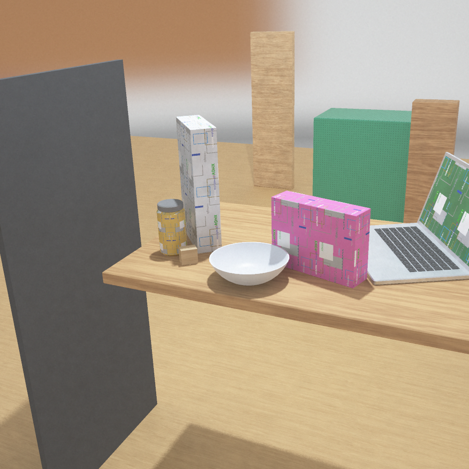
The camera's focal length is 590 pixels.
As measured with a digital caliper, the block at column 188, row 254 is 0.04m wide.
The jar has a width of 0.06m.
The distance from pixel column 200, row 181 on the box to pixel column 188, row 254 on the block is 0.16m.
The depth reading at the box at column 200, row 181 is 1.29m.
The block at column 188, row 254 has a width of 0.04m.
